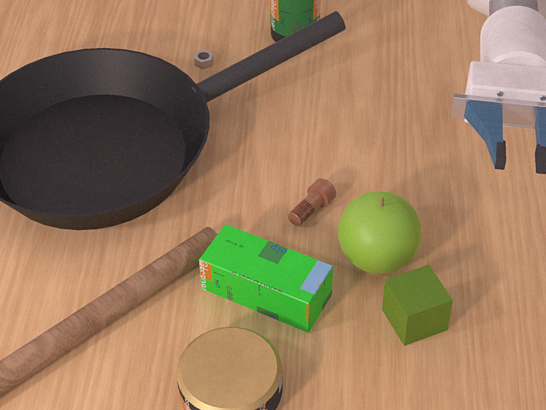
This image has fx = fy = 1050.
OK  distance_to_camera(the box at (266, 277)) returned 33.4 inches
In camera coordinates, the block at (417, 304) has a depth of 32.6 inches.
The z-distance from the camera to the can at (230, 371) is 31.3 inches.
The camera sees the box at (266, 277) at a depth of 33.4 inches.
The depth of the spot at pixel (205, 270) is 34.2 inches.
